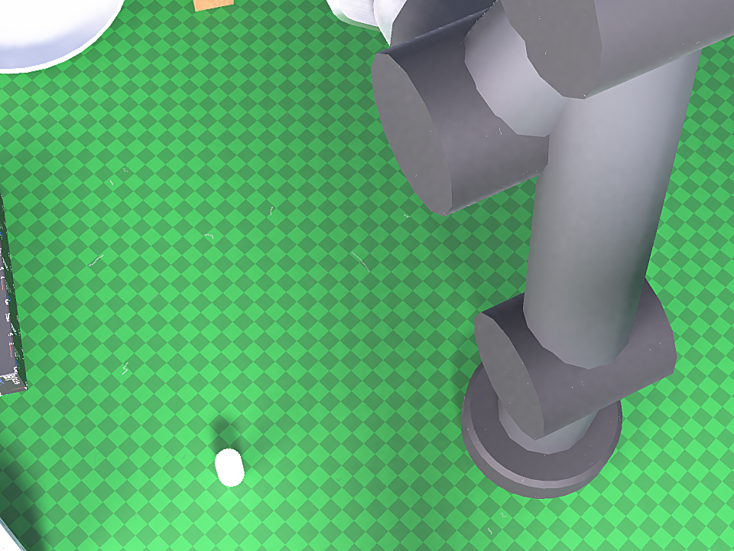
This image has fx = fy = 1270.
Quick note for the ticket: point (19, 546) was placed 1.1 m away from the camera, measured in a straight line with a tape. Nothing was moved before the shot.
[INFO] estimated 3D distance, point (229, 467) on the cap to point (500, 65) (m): 0.548
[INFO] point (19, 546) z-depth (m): 1.1
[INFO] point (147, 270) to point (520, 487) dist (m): 0.428
